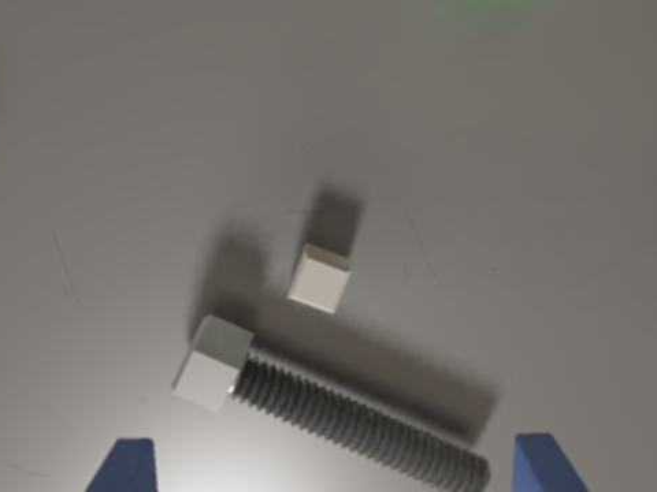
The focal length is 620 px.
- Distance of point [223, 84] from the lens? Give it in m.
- 0.231 meters
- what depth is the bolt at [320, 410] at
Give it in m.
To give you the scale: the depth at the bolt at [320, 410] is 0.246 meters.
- 0.246 meters
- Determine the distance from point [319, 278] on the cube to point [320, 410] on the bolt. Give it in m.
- 0.054 meters
